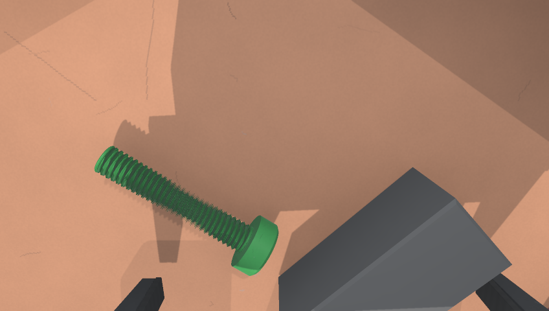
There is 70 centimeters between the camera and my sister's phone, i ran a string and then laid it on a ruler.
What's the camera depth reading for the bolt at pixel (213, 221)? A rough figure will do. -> 11 centimeters
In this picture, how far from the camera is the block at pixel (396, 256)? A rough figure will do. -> 9 centimeters
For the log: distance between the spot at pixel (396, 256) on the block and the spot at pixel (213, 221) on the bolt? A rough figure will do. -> 6 centimeters
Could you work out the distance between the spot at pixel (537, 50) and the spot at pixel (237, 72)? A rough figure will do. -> 10 centimeters
